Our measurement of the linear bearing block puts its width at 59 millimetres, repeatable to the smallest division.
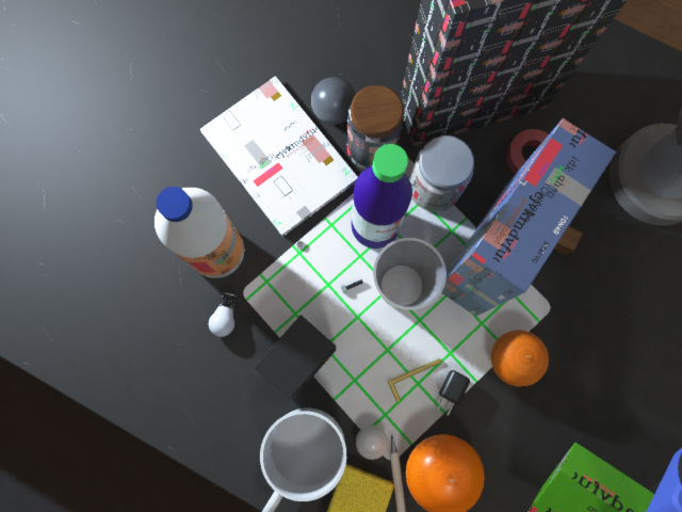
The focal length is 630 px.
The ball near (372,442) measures 34 millimetres across.
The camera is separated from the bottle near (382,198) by 611 millimetres.
